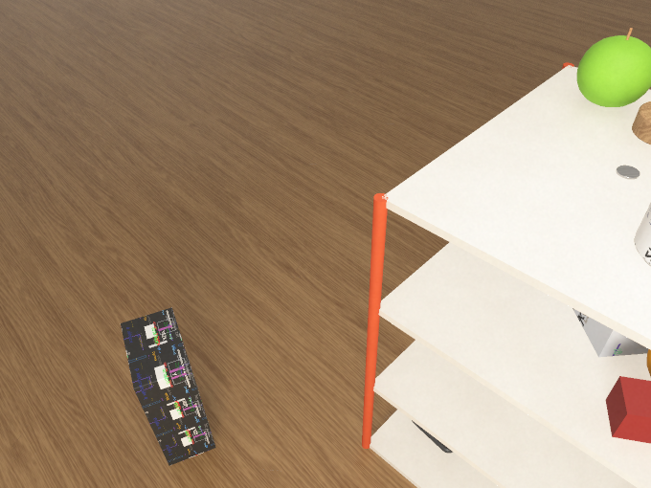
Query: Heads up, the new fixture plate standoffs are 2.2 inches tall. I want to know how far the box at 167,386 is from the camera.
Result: approximately 23.6 inches
